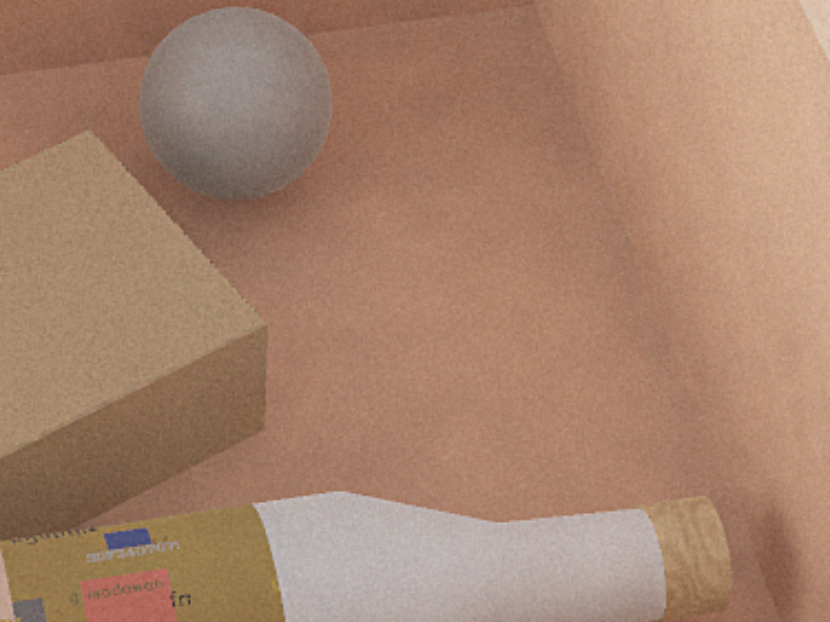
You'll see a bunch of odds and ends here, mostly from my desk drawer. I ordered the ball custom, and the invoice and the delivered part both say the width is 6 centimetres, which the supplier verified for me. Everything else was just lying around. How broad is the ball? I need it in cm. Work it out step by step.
Actual span = 6.0 cm (given)
So the width is 6.0 cm.
